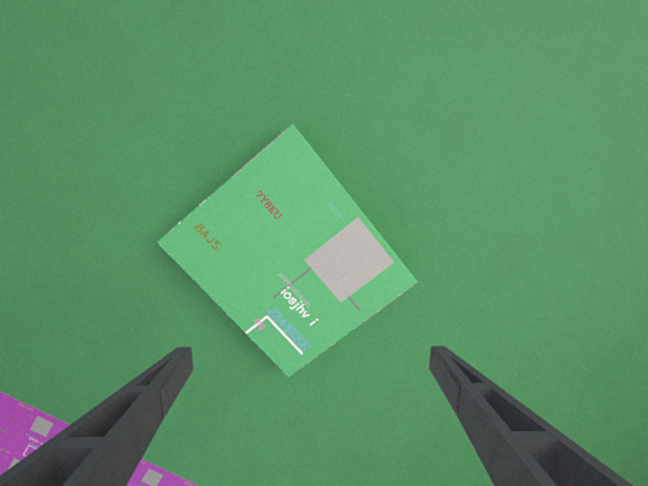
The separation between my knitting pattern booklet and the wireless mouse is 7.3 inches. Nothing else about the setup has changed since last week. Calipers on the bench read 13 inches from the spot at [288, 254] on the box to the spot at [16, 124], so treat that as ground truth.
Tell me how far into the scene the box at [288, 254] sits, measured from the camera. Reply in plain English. Depth: 14.4 inches.
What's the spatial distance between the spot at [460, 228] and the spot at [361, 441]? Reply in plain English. 13.1 inches
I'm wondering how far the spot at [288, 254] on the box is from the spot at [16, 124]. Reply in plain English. That's given as 13 inches.
